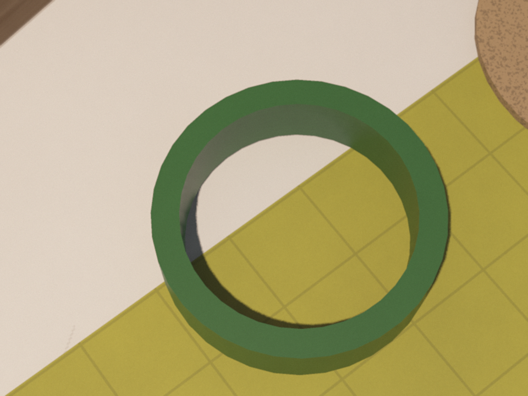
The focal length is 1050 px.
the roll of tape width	94 mm
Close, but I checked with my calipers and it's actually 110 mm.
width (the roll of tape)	110 mm
